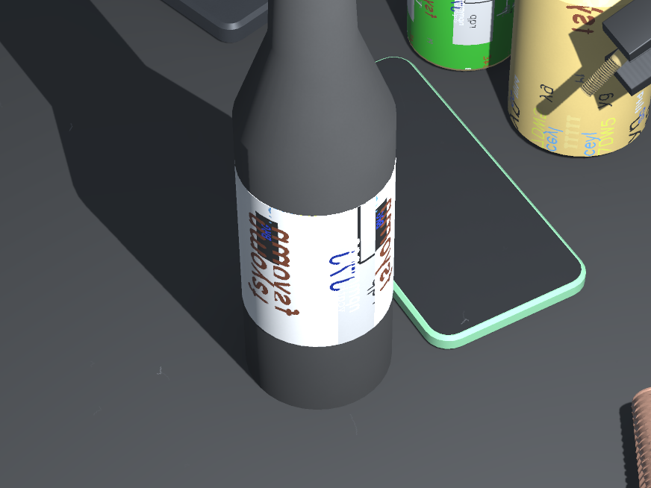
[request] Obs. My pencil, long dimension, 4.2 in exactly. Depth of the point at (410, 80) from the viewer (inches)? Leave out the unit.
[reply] 40.1
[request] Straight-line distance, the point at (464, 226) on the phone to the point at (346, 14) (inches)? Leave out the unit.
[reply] 8.1
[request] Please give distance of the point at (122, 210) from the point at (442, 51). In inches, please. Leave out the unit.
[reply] 6.5
